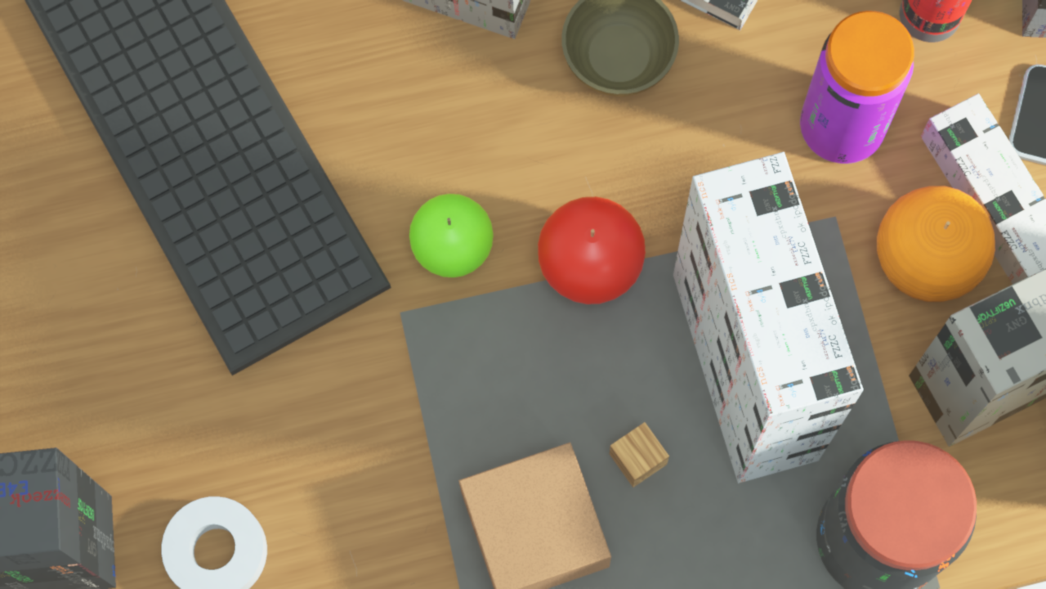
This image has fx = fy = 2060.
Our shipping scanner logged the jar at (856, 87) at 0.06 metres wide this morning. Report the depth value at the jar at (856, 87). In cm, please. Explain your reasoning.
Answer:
Physical span ~ 6.0 cm (your figure)
Edge pixels: (813, 72), (899, 101)
Span in pixels = sqrt((899 - 813)**2 + (101 - 72)**2) = 91 px
Depth = focal length * physical span / span in pixels = 2060 * 6.0 / 91 = 135.8 cm
